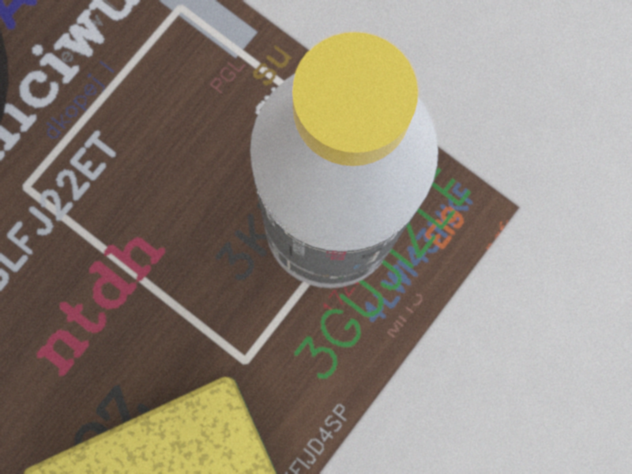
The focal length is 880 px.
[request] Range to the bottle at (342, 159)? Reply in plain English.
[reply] About 21.4 centimetres.
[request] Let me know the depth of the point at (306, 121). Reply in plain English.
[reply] Looks like 20.8 centimetres.
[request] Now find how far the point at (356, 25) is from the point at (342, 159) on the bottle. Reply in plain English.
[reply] 114.1 centimetres
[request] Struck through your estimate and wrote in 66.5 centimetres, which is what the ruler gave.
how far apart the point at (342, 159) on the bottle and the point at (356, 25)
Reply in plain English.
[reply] It comes to 66.5 centimetres.
